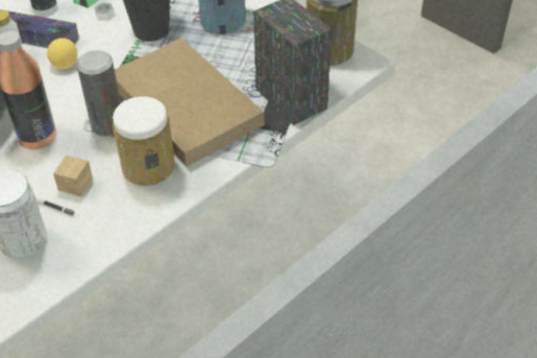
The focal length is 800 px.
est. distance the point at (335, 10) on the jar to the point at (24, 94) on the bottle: 0.484m
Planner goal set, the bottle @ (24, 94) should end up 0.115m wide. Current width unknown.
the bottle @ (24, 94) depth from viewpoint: 1.146m
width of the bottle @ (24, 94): 0.059m
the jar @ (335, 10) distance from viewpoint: 1.234m
